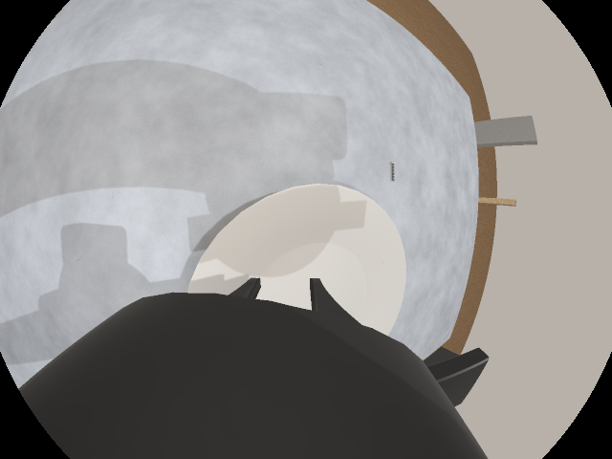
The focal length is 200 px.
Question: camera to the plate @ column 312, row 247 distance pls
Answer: About 183 millimeters.

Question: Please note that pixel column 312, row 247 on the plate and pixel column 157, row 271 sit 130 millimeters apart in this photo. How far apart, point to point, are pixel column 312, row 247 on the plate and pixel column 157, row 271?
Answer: 130 millimeters.

